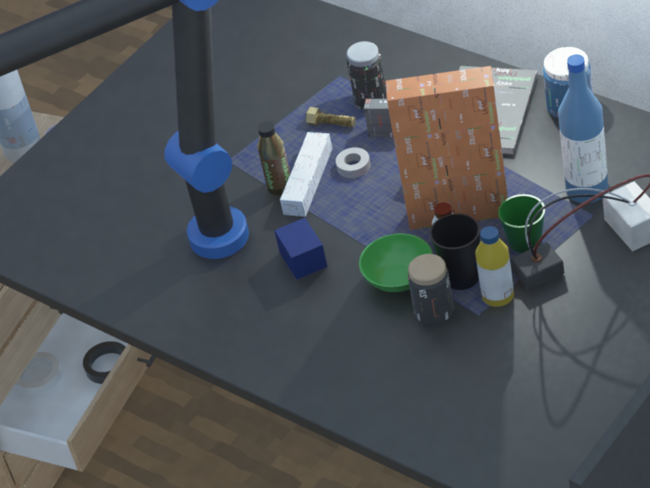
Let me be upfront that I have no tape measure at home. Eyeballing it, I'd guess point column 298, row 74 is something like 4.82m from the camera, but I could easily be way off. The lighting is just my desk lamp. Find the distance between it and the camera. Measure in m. 3.98m.
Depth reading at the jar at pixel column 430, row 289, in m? 3.39m.
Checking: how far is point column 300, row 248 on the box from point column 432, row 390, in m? 0.38m.
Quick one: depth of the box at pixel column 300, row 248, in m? 3.55m.
